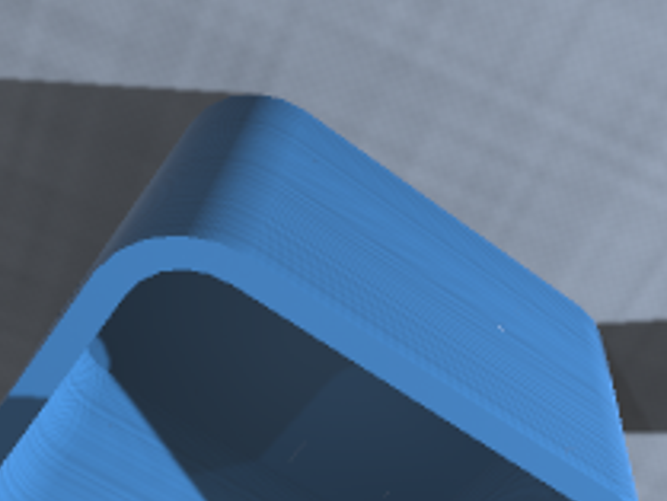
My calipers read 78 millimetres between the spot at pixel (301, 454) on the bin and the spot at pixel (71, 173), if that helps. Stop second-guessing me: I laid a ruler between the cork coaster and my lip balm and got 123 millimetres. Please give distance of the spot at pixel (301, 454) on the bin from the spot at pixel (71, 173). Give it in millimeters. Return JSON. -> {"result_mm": 78}
